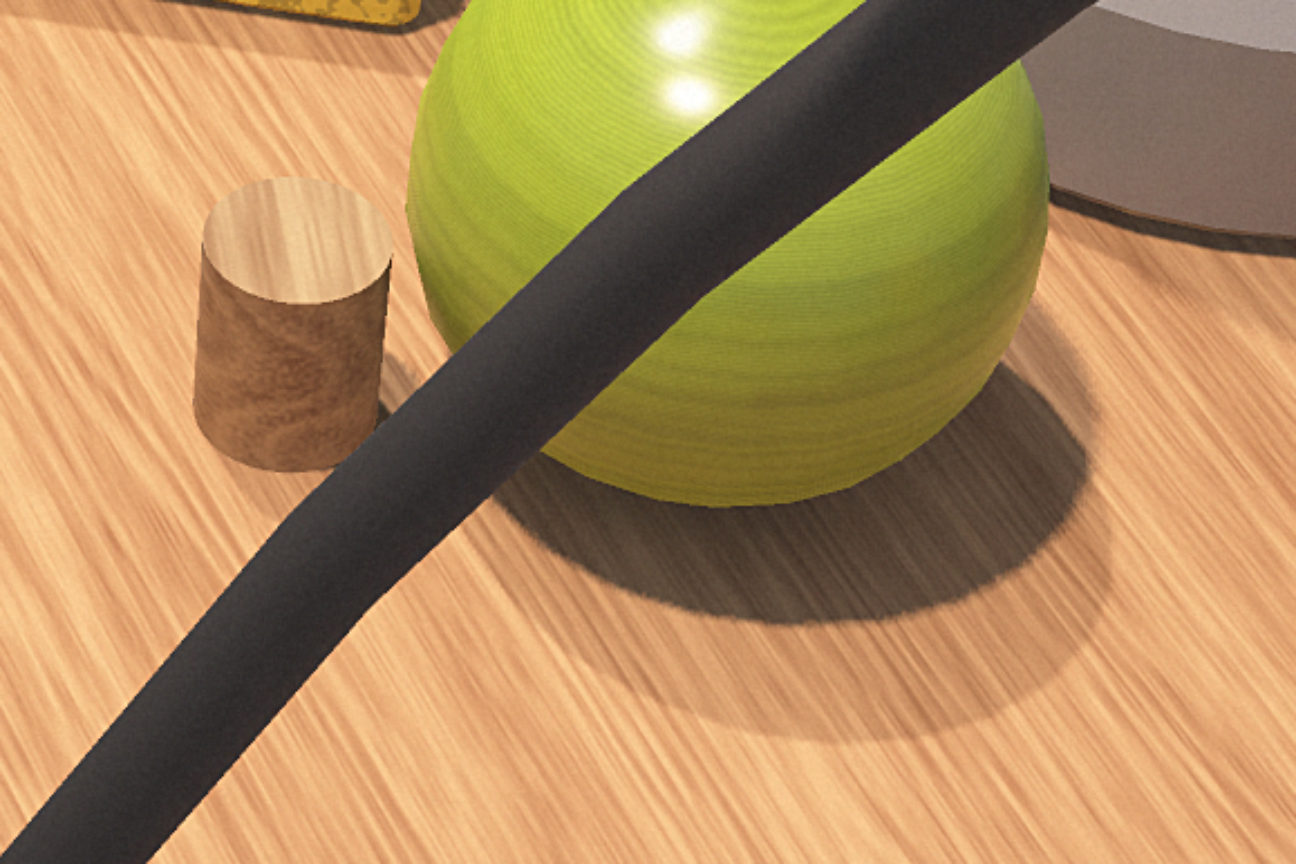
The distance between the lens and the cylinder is 50.4 centimeters.
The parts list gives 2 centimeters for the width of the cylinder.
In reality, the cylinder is 2 centimeters wide.
